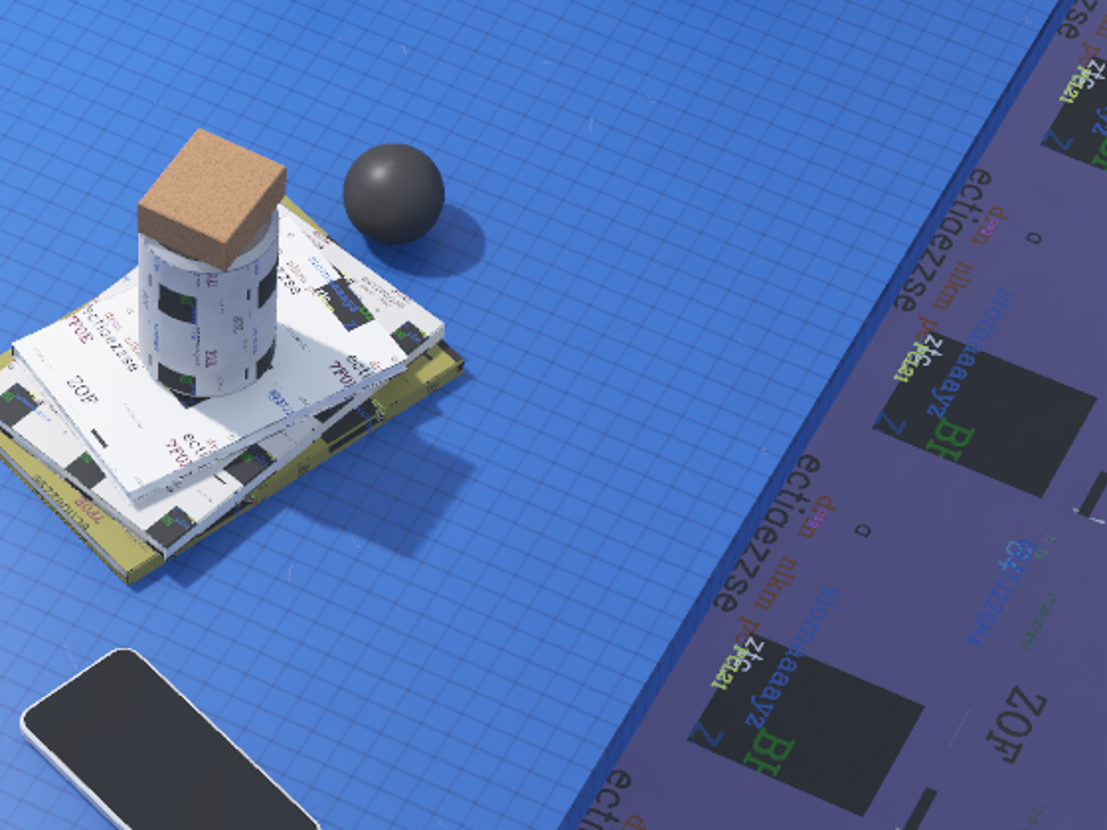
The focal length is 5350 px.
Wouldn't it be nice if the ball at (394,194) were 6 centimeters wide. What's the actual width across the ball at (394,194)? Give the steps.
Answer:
Depth ≈ 294.7 cm
Endpoints: (357, 229), (427, 159)
Size in the image = √((427 - 357)² + (229 - 159)²) = 99 px
Real size = depth × size in the image / focal length = 294.7 × 99 / 5350 = 5.5 cm
